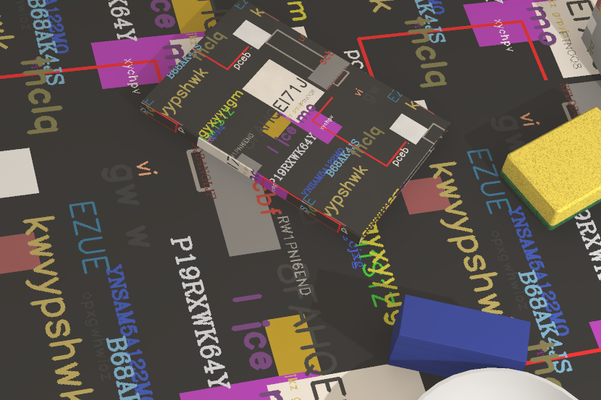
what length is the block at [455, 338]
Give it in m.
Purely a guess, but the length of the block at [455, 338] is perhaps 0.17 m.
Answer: 0.11 m
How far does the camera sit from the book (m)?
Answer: 1.6 m
